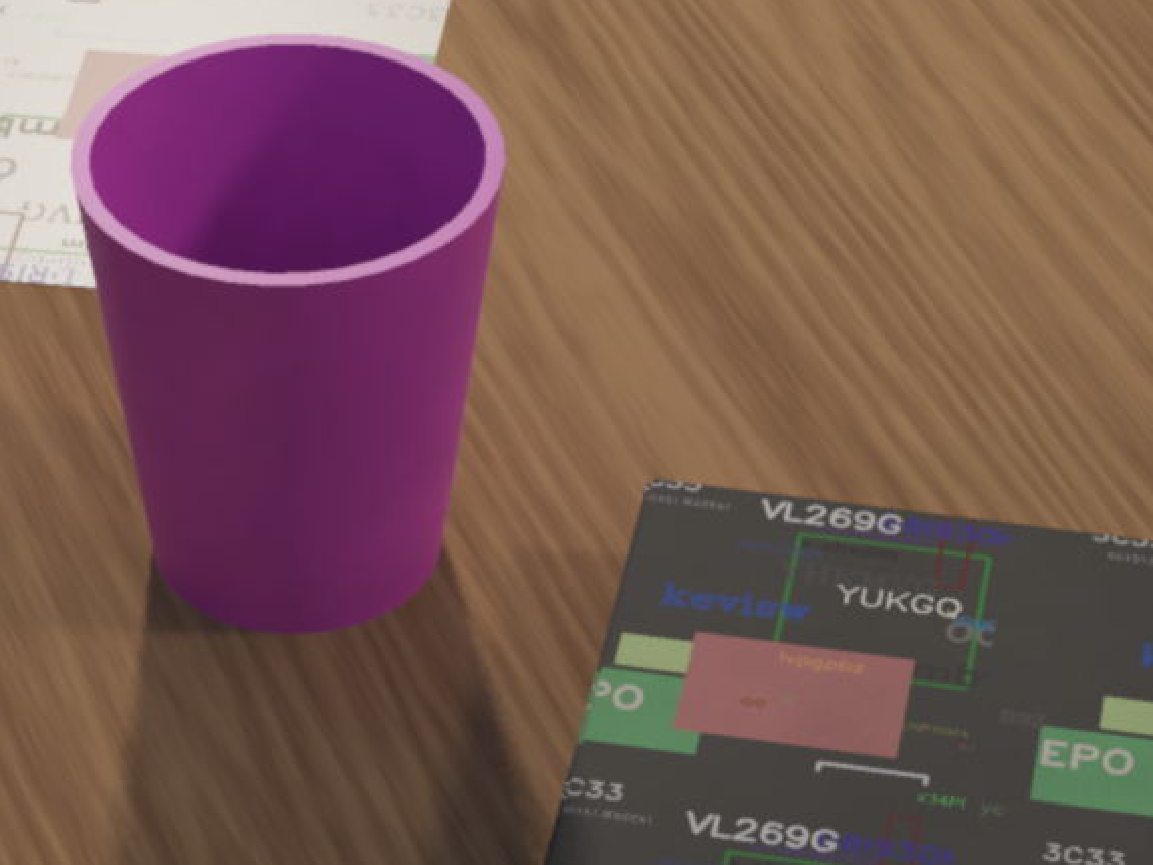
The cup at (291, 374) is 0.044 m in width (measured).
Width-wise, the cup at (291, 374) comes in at 0.044 m.
